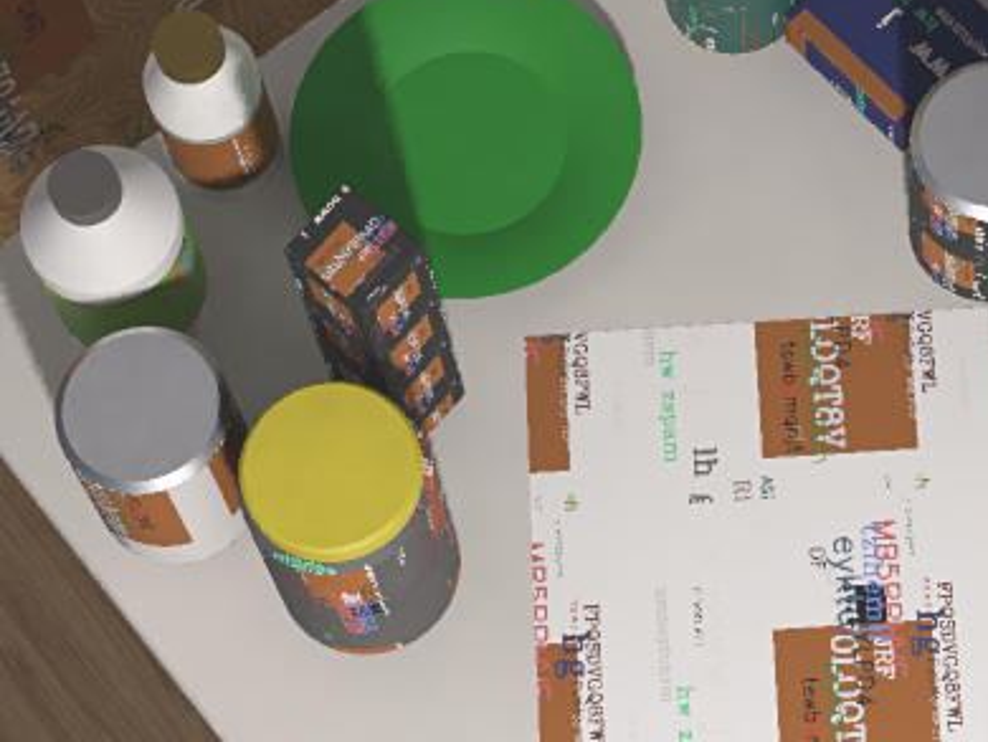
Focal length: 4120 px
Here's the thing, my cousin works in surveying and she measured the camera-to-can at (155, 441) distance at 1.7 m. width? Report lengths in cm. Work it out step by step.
Distance = 170.0 cm (your figure)
Edge pixels: (82, 484), (236, 407)
Span in the image = sqrt((236 - 82)^2 + (484 - 407)^2) = 172 px
Actual span = distance * span in the image / focal length = 170.0 * 172 / 4120 = 7.1 cm
